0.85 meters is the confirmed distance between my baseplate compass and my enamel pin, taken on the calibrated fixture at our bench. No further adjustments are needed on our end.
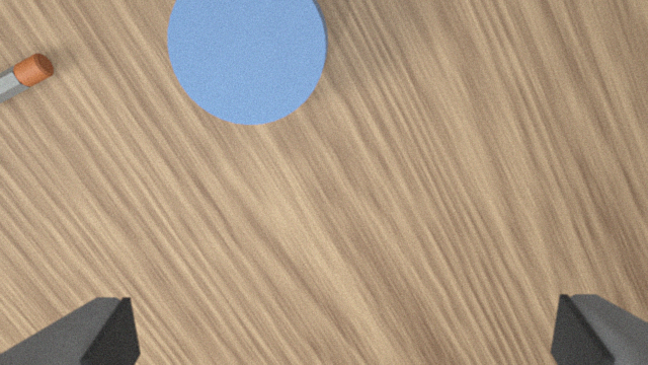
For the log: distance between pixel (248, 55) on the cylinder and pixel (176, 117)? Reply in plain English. Straight line: 0.056 meters.
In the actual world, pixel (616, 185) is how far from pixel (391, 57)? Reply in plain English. Approximately 0.119 meters.
